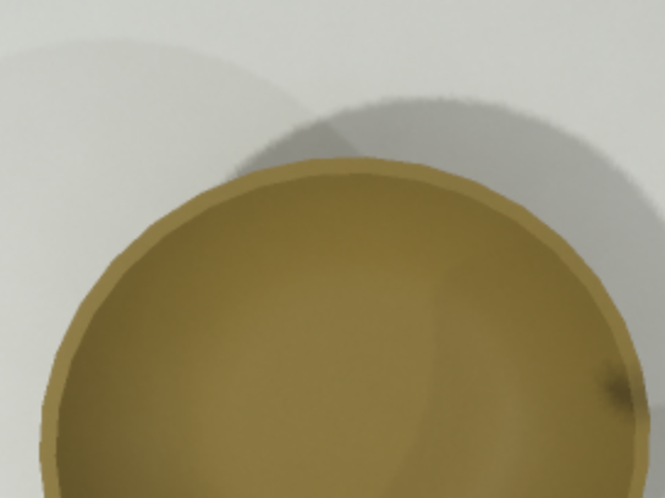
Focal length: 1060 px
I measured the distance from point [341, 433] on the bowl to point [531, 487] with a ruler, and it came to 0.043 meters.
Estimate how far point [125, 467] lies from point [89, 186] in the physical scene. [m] 0.057
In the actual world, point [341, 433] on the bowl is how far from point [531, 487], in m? 0.043
